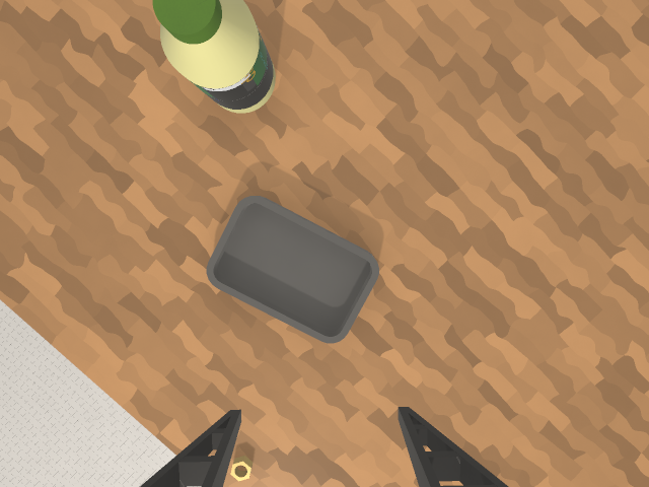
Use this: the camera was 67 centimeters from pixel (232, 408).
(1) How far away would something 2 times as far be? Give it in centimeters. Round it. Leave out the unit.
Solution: 134
